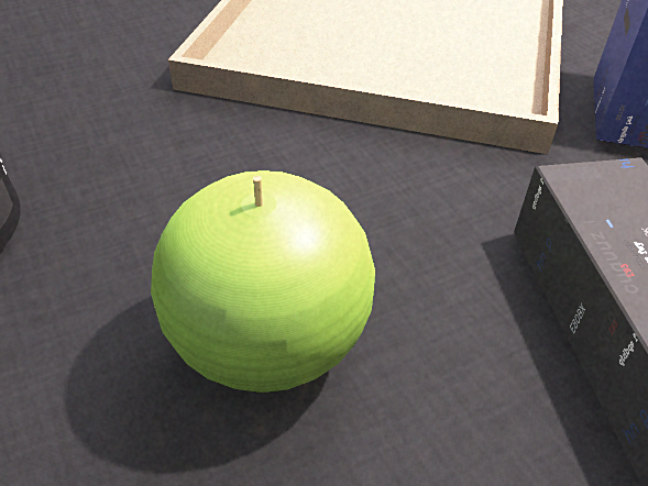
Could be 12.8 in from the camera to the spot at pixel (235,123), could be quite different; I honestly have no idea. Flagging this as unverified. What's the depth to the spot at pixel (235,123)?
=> 13.5 in.
